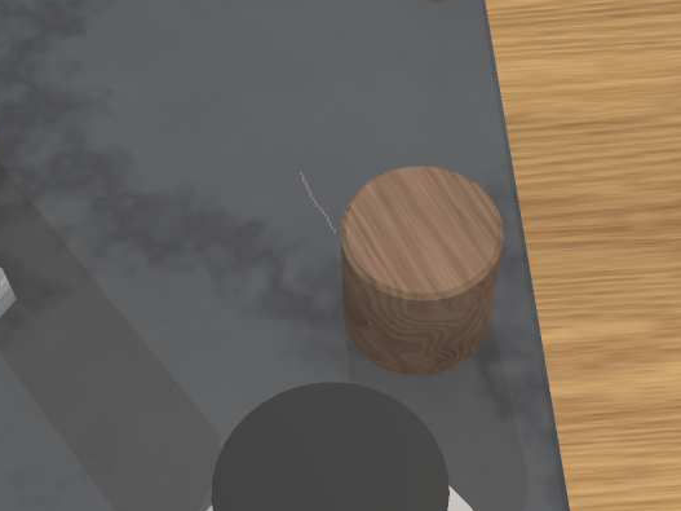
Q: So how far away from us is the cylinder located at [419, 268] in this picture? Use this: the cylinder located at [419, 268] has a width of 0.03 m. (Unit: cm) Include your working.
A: Real size ≈ 3.0 cm (from the question)
Edges: (343, 270), (496, 270)
Apparent size = 496 − 343 = 153 px
Focal length ≈ 1220 px
Depth = focal length × real size ÷ apparent size = 1220 × 3.0 ÷ 153 = 23.9 cm
